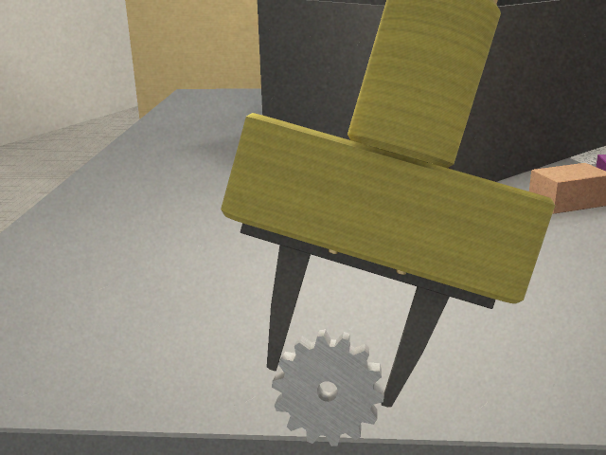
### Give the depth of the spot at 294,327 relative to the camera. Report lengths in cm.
about 54.5 cm

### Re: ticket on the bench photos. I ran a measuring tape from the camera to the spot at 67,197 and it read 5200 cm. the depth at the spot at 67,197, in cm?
That 5200 cm doesn't fit this picture. I'd estimate 84.7 cm.

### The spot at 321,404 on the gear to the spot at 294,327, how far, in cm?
about 21.3 cm

